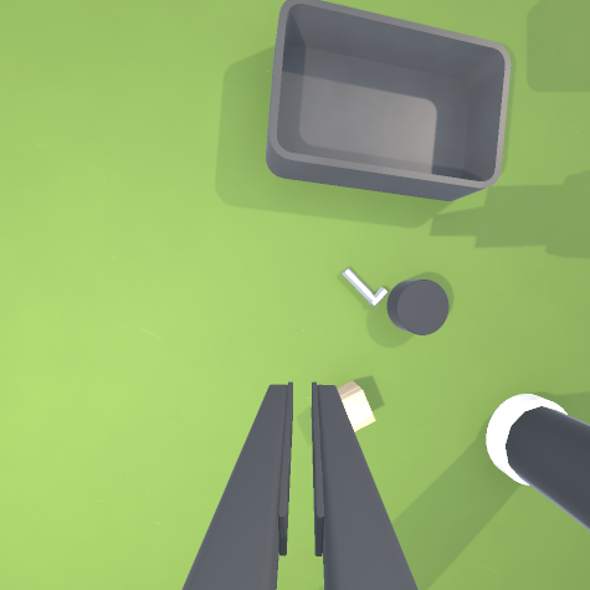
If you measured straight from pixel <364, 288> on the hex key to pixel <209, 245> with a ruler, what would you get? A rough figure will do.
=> 15 cm
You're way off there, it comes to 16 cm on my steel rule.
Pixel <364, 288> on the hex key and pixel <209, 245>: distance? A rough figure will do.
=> 16 cm
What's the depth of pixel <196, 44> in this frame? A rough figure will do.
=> 31 cm
